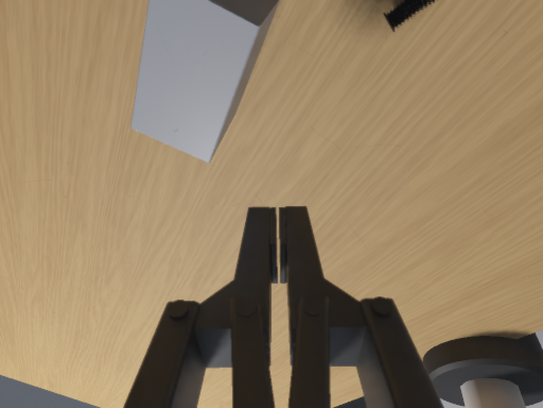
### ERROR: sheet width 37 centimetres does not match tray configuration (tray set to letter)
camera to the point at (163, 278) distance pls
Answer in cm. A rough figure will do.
27 centimetres.

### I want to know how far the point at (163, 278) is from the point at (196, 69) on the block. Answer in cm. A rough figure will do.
20 centimetres.

